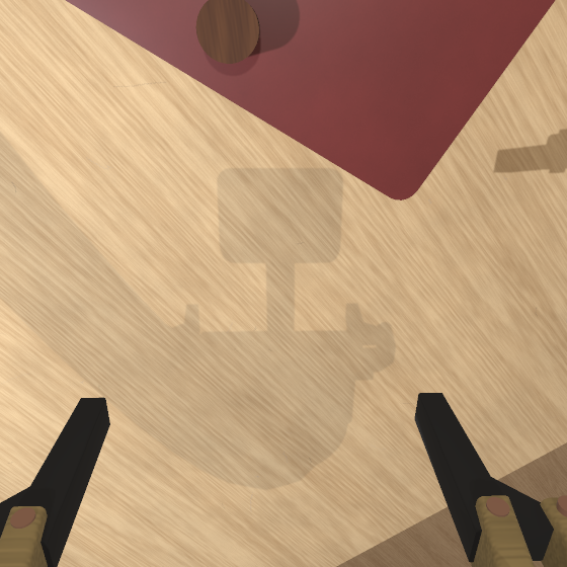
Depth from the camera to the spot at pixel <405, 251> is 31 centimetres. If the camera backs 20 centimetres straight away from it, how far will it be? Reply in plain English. Going by the figure you gave, it's 51 centimetres.
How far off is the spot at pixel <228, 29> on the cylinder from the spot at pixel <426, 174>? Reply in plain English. The segment joining the spot at pixel <228, 29> on the cylinder and the spot at pixel <426, 174> has a length of 12.9 centimetres.
